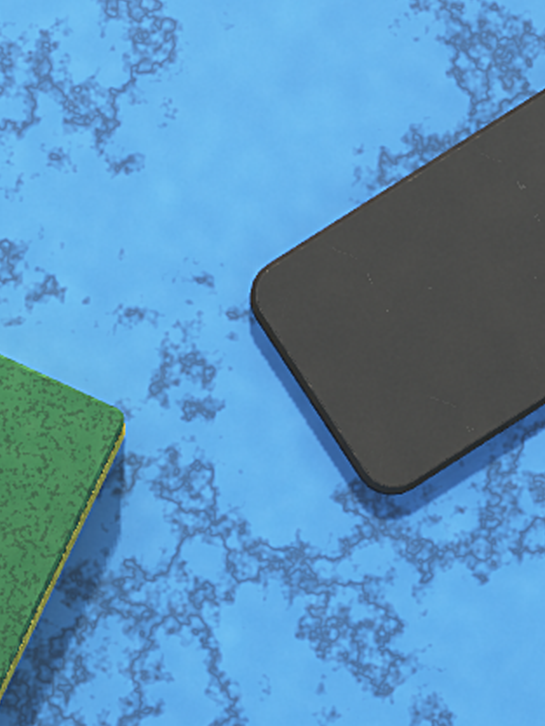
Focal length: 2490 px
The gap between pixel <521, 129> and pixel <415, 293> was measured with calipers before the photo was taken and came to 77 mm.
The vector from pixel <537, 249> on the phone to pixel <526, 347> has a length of 38 mm.
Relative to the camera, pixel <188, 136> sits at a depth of 989 mm.
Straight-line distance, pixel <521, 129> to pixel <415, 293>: 77 mm.
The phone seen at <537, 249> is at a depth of 976 mm.
